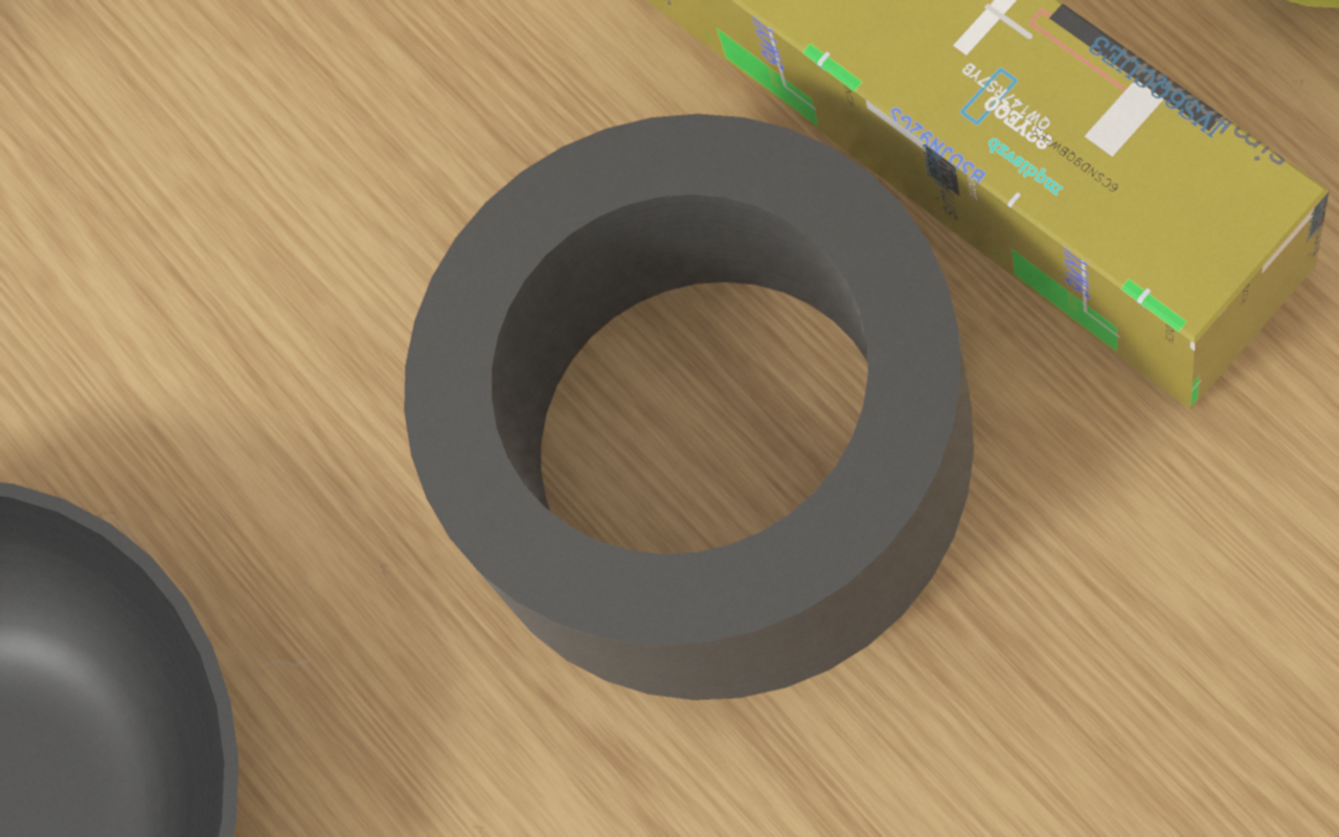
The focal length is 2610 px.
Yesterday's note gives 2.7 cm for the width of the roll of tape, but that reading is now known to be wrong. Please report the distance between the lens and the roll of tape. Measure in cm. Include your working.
Physical size ≈ 11.1 cm
Opposite edges: (490, 585), (912, 220)
Size in the image = √((912 − 490)² + (585 − 220)²) = 558 px
Distance from the camera = focal length × physical size ÷ size in the image = 2610 × 11.1 ÷ 558 = 51.9 cm
